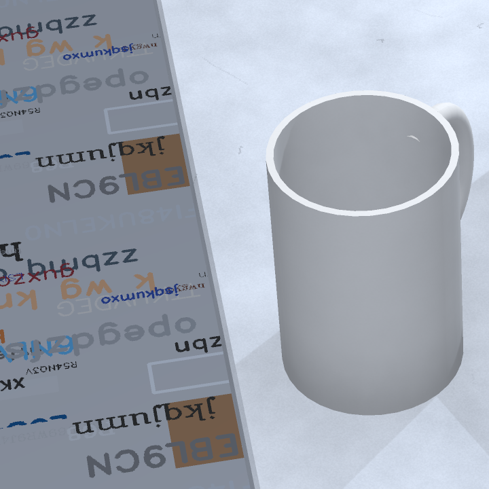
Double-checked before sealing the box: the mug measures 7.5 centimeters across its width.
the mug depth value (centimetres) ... 111.8
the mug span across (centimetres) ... 7.5
